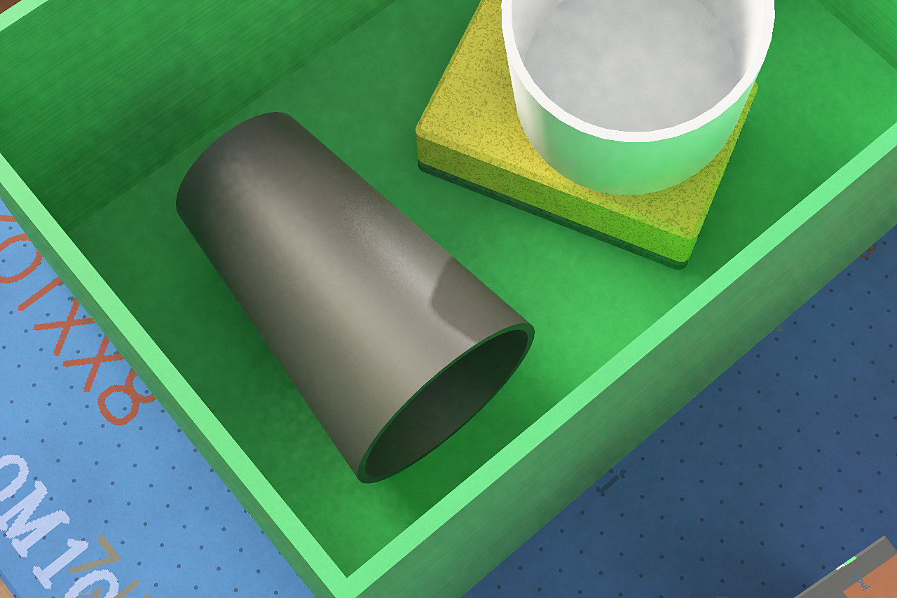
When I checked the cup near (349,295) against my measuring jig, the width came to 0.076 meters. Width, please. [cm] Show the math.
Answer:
Real span = 7.6 cm (your figure)
So the width is 7.6 cm.
